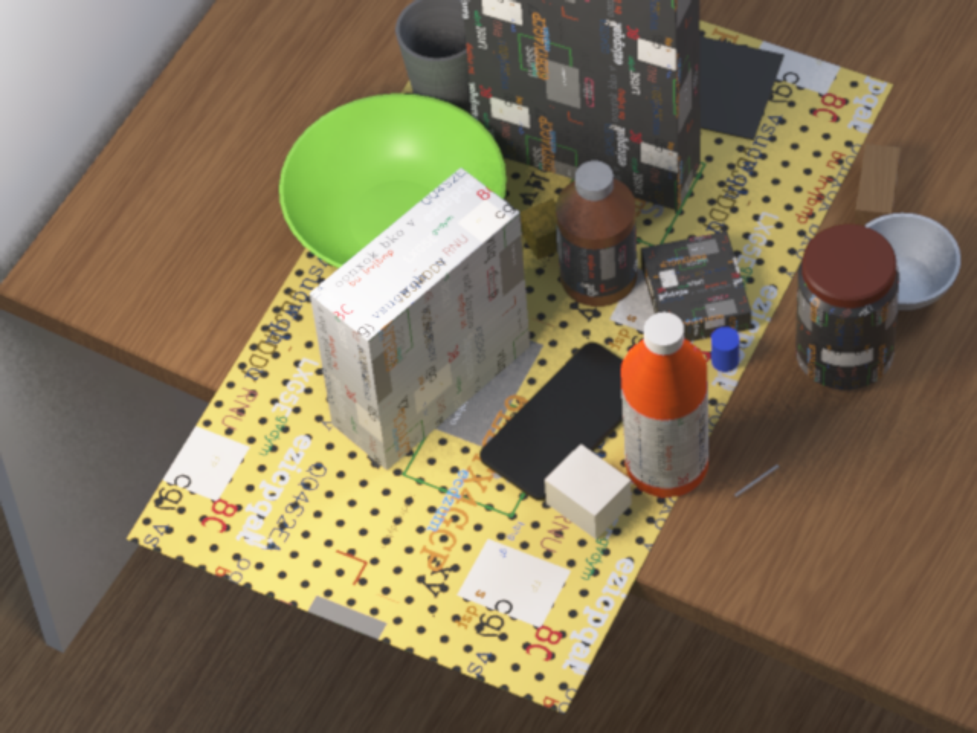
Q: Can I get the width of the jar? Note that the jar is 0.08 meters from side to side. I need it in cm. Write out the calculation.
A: Physical size = 8.0 cm (given)
Answer: 8.0 cm
